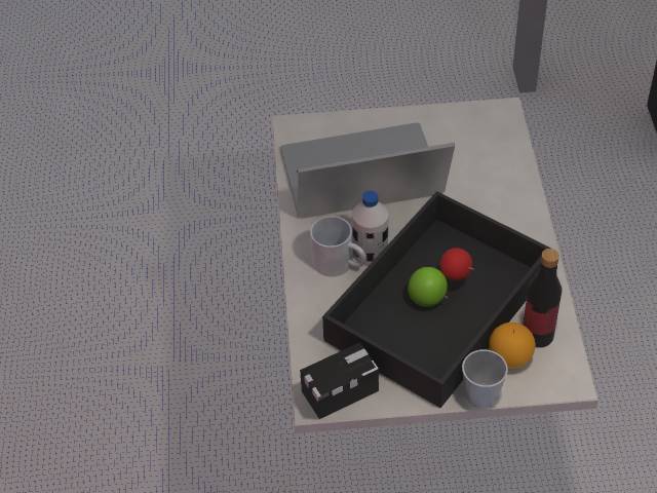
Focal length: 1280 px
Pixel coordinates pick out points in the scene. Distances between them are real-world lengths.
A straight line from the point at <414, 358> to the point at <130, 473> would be 3.4 ft long.
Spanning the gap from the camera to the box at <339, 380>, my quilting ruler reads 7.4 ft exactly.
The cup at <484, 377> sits 7.6 ft from the camera.
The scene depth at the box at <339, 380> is 7.4 ft.
